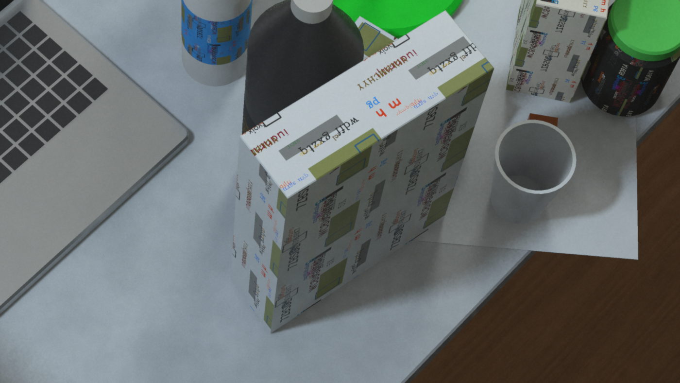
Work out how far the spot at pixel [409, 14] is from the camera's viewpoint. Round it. I'd estimate 1.6 meters.
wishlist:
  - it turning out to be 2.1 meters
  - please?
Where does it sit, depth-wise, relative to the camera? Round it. Somewhere near 1.6 meters.
